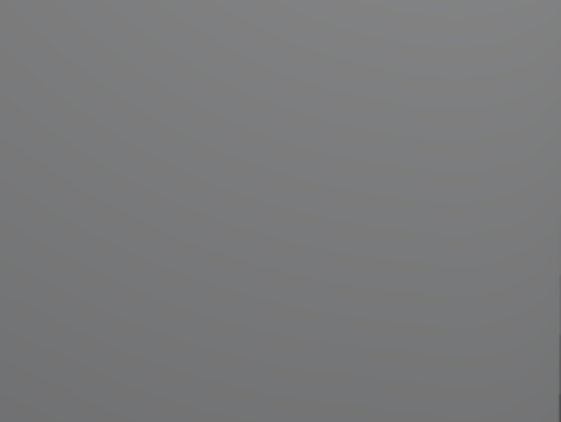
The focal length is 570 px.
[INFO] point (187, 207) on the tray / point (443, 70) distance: 8 cm
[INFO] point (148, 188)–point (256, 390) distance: 7 cm
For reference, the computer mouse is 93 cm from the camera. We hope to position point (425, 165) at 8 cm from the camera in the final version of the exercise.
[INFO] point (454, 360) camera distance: 19 cm
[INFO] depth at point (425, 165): 17 cm
